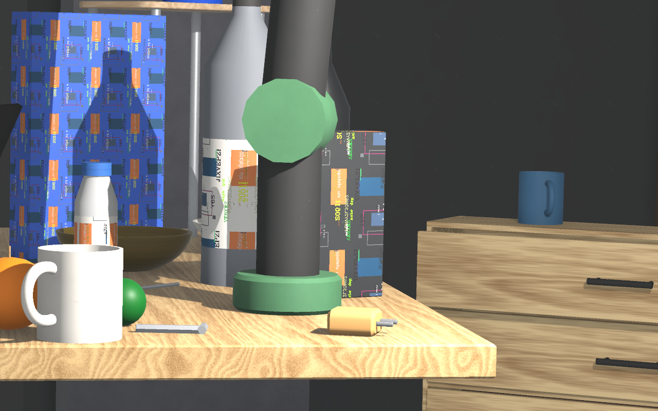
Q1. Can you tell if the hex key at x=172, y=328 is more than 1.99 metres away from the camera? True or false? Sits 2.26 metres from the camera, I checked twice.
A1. true

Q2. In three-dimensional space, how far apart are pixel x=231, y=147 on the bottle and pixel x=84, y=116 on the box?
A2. around 0.37 metres

